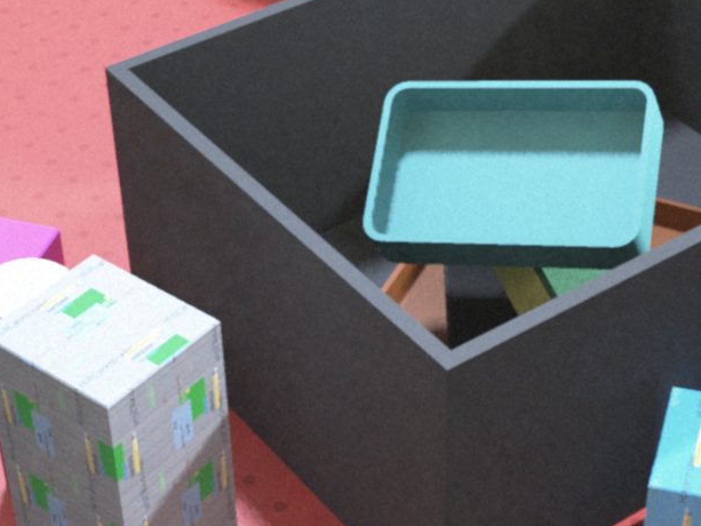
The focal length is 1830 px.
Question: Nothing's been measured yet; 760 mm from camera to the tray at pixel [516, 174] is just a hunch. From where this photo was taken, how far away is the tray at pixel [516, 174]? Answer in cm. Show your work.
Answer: Real size ~ 10.0 cm
Edge pixels: (510, 267), (516, 81)
Apparent size = sqrt((516 - 510)**2 + (267 - 81)**2) = 186 px
Depth = focal length * real size / apparent size = 1830 * 10.0 / 186 = 98.4 cm
